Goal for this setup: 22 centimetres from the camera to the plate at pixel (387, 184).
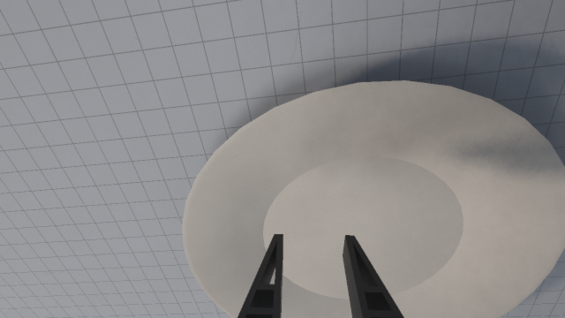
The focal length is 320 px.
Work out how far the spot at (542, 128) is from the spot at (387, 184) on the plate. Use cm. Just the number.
7.7
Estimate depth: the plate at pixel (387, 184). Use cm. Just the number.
17.1
